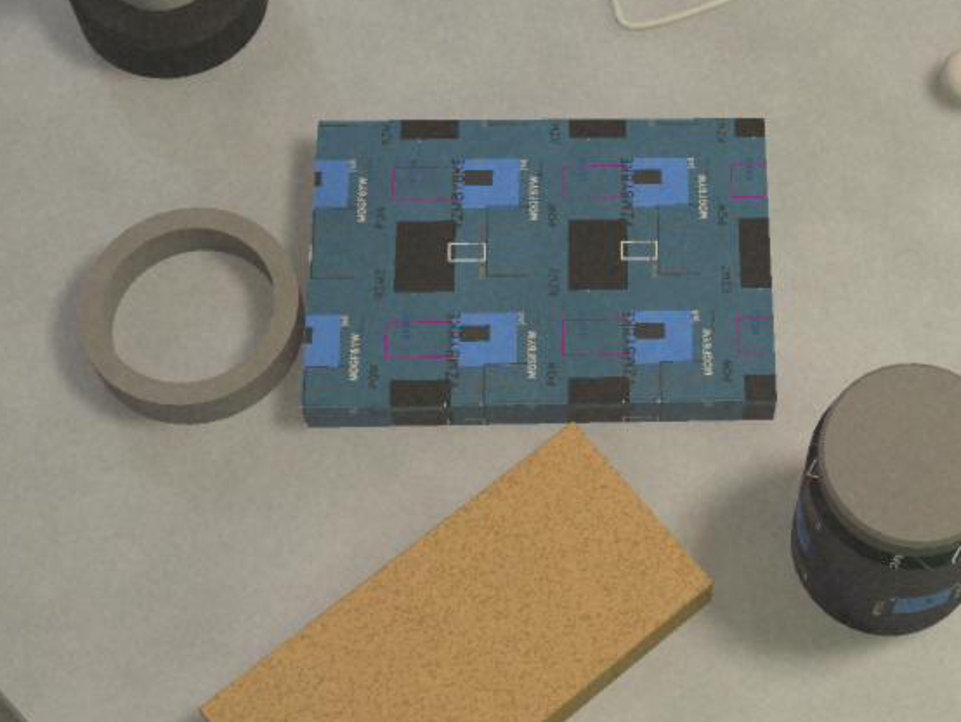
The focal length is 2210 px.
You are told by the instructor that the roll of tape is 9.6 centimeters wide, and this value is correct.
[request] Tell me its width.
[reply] 9.6 centimeters
